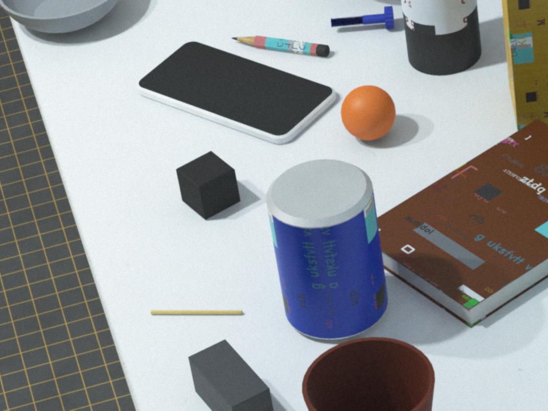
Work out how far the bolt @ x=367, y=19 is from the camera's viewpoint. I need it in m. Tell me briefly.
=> The depth of the bolt @ x=367, y=19 is 1.89 metres.
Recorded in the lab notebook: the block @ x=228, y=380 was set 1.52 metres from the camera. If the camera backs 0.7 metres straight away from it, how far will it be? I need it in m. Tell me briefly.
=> That comes to 2.22 metres.
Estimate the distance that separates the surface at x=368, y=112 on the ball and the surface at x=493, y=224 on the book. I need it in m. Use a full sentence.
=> The segment joining the surface at x=368, y=112 on the ball and the surface at x=493, y=224 on the book has a length of 0.15 metres.
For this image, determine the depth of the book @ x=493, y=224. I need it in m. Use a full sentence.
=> Relative to the camera, the book @ x=493, y=224 sits at a depth of 1.63 metres.
